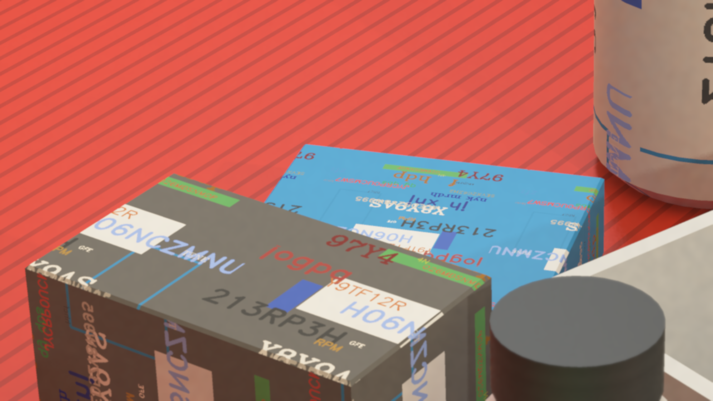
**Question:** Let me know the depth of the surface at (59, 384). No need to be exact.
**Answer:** Relative to the camera, the surface at (59, 384) sits at a depth of 66cm.

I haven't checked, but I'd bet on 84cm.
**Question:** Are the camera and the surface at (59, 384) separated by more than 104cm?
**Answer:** no

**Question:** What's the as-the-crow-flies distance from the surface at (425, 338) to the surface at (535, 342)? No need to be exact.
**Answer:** Measured point to point, the surface at (425, 338) and the surface at (535, 342) are 16cm apart.

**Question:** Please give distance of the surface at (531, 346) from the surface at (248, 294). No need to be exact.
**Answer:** Measured in 3D, the distance from the surface at (531, 346) to the surface at (248, 294) is 18cm.

